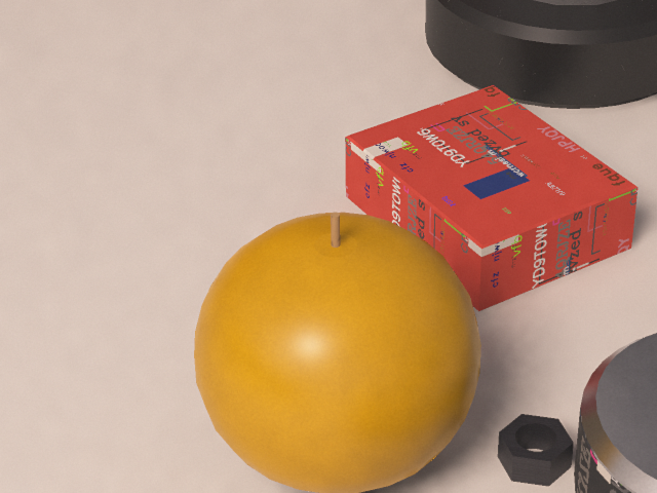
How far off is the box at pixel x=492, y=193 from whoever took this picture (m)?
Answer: 0.582
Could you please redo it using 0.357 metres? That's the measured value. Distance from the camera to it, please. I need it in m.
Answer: 0.357
